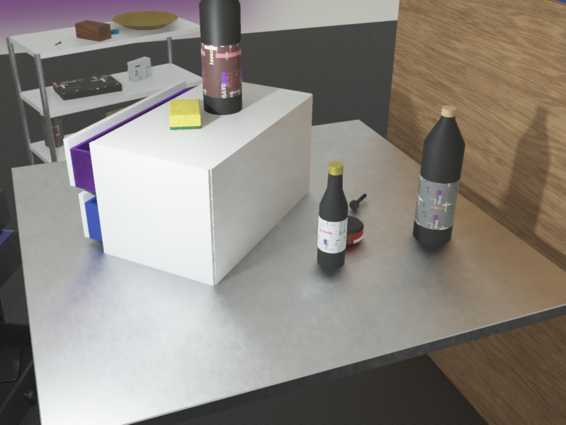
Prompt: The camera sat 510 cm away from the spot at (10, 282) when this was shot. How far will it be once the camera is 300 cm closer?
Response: 210 cm

